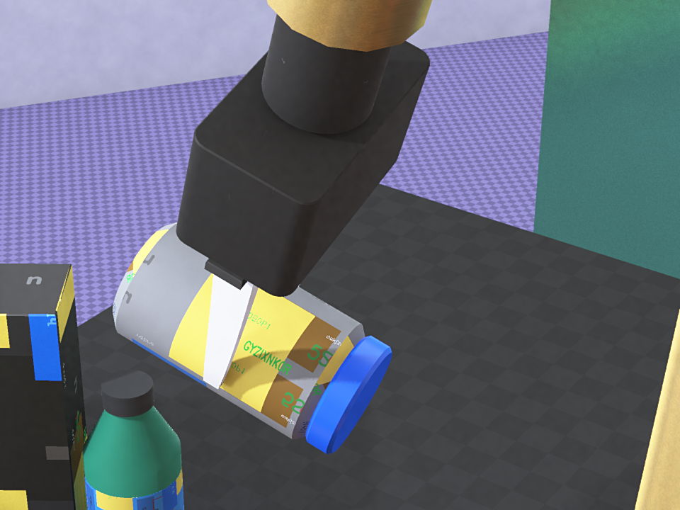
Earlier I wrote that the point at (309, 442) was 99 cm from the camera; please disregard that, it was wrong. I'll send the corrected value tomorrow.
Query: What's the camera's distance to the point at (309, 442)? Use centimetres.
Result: 76.7 cm
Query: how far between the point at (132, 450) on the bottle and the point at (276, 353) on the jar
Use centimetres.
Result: 19.9 cm
